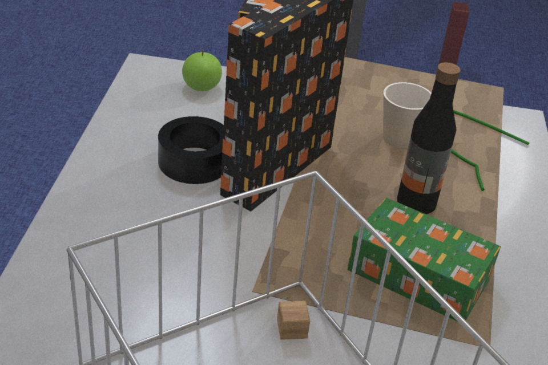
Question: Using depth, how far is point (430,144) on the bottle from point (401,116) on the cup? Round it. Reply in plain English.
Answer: They're about 0.17 m apart.

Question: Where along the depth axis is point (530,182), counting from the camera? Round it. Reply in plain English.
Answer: About 1.29 m.

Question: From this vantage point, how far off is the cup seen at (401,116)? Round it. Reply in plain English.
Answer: Close to 1.29 m.

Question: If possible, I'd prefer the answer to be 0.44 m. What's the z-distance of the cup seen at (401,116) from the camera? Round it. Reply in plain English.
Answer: About 1.29 m.

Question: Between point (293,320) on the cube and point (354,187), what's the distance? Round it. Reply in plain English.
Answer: About 0.33 m apart.

